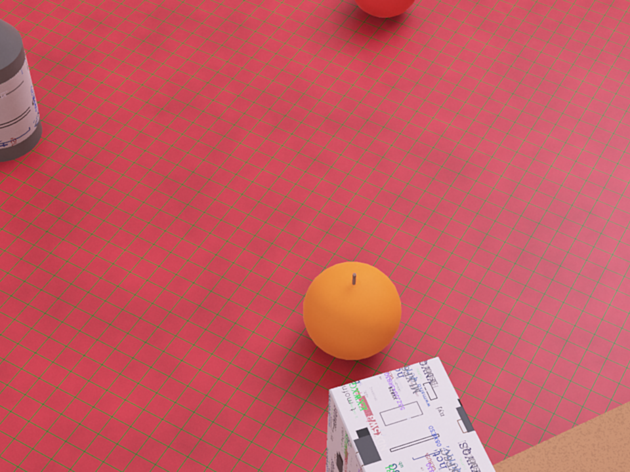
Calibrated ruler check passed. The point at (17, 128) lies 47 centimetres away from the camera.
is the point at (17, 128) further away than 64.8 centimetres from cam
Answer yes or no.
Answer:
no
